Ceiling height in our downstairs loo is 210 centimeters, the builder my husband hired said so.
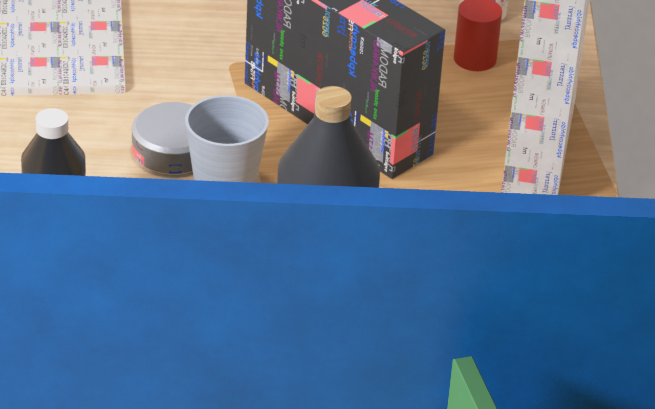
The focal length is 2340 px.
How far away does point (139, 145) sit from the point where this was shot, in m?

2.35

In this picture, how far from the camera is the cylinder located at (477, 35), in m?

2.49

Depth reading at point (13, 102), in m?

2.44

